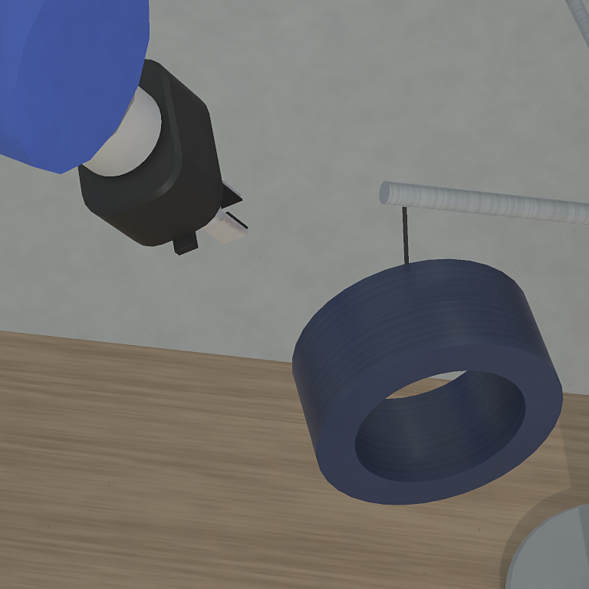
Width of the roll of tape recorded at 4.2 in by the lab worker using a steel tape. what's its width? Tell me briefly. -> Edge to edge, the roll of tape spans 4.2 in.
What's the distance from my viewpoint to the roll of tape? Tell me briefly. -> The distance from the camera to the roll of tape is 28.3 in.
